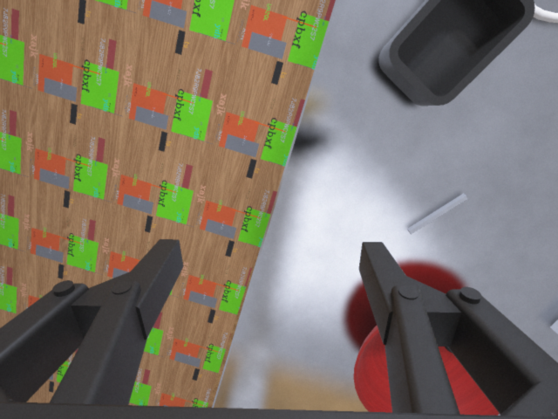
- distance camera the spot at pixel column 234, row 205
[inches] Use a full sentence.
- The spot at pixel column 234, row 205 has a depth from the camera of 51.9 inches.
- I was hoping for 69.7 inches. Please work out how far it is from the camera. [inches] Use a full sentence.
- The camera is separated from the spot at pixel column 234, row 205 by 51.9 inches.
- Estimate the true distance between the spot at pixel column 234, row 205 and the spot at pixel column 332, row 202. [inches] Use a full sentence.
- The direct distance between the spot at pixel column 234, row 205 and the spot at pixel column 332, row 202 works out to 40.3 inches.
